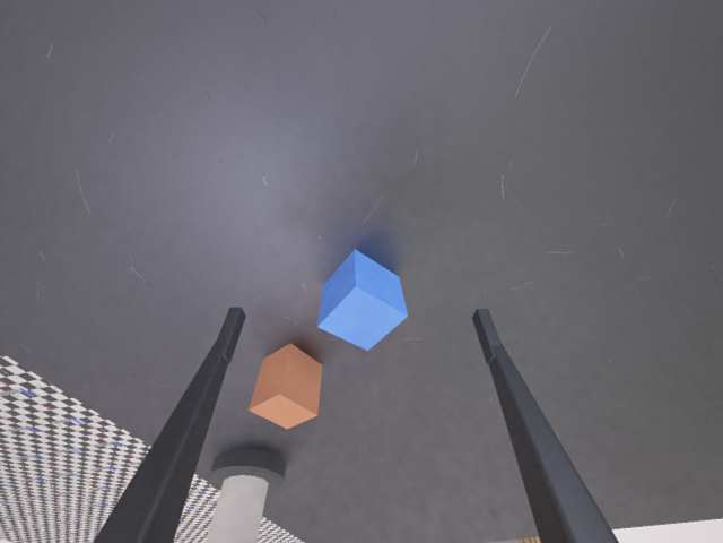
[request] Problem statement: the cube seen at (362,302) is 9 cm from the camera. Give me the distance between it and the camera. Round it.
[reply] 9 cm
